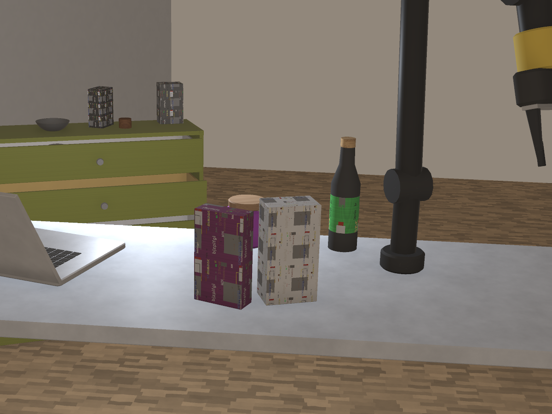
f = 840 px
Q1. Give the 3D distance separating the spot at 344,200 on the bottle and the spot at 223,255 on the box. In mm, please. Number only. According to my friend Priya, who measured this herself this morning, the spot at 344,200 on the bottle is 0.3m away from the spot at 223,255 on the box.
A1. 300

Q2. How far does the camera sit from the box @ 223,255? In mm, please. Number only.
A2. 1131

